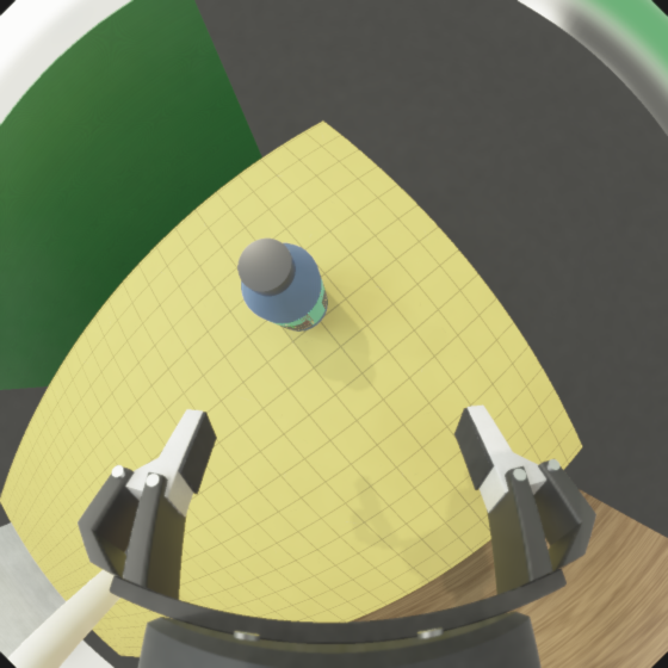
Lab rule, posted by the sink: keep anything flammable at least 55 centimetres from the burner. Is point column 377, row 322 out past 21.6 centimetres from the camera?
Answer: yep
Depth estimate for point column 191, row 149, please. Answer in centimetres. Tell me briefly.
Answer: I'd say 50.7 centimetres.
